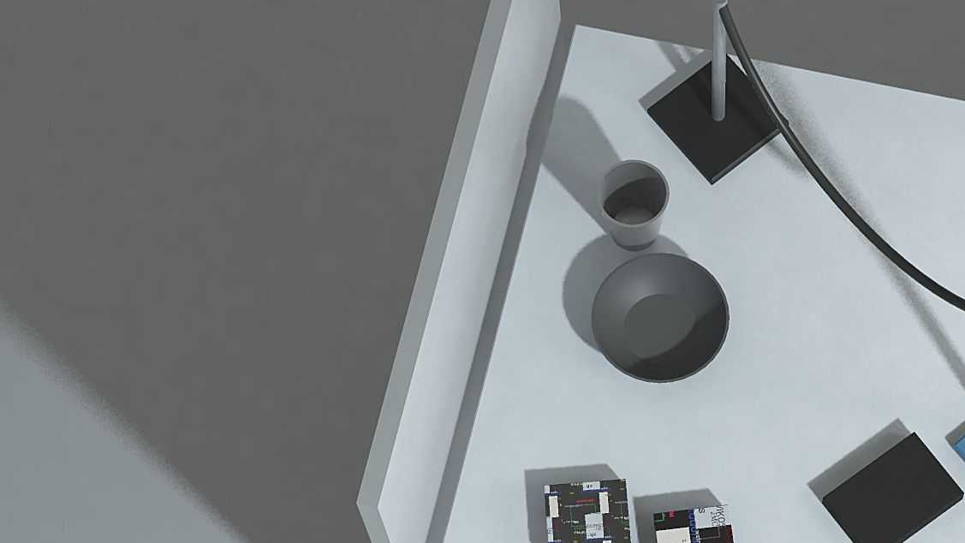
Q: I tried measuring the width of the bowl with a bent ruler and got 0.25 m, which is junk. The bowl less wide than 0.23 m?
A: Yes.
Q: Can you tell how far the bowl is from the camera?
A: 3.09 m.
